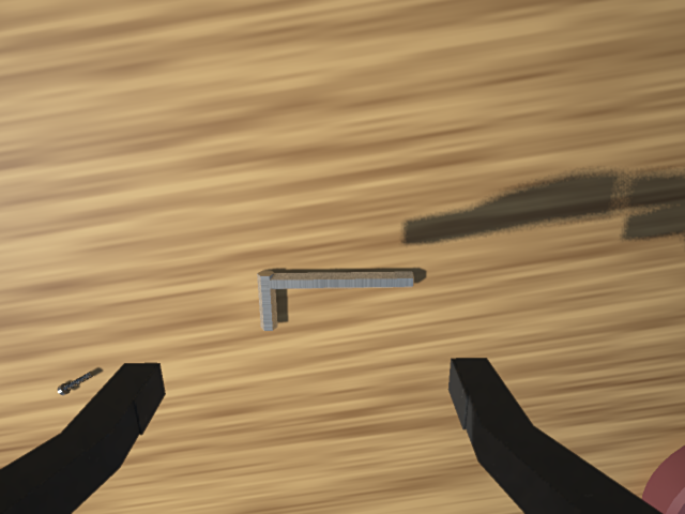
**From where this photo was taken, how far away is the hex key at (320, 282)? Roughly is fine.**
roughly 0.2 m

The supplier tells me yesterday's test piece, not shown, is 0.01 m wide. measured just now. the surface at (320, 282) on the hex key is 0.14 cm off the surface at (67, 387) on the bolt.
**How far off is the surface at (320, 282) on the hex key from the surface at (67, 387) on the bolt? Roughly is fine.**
I think there's been a mix-up: it looks like 0.14 m, not 0.14 cm.

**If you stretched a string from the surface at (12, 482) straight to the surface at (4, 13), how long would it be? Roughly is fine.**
roughly 0.17 m

